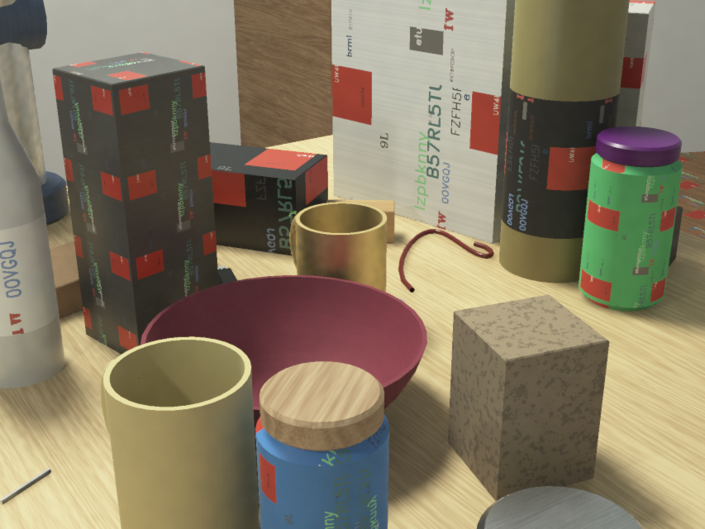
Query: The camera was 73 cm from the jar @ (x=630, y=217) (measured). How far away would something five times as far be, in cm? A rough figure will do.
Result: 365 cm.
